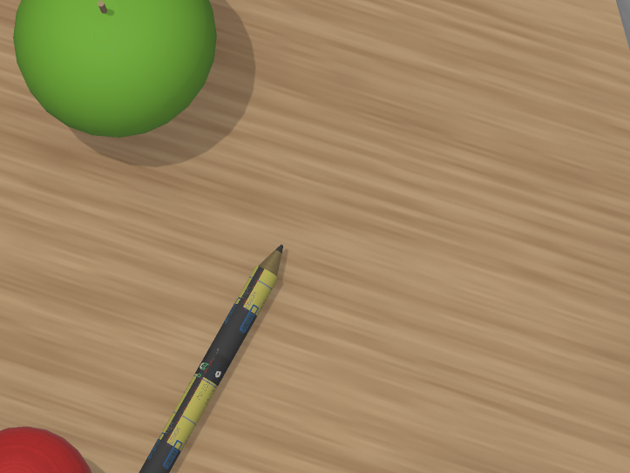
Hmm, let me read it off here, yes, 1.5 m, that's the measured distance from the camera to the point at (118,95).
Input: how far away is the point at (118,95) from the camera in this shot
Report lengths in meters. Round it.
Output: 1.5 m
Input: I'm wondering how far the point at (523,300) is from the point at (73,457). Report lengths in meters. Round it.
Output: around 0.2 m
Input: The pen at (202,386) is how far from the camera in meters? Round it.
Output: around 1.5 m
